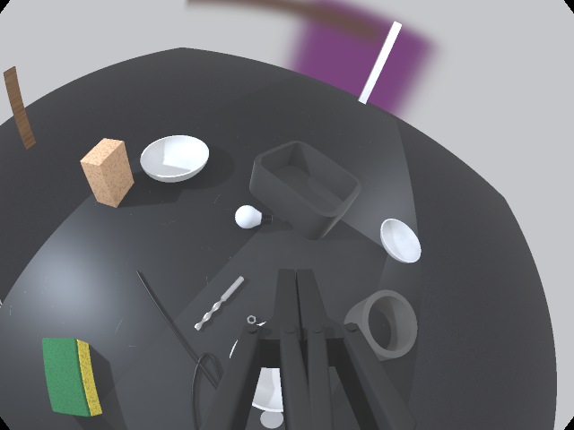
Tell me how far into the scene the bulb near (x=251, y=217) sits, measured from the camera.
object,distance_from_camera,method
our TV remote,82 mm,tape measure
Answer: It's roughly 305 mm from the lens.
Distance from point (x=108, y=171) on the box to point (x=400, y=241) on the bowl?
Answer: About 524 mm apart.
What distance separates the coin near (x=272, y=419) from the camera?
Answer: It's roughly 165 mm from the lens.
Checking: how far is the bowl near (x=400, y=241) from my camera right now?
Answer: I'd say 395 mm.
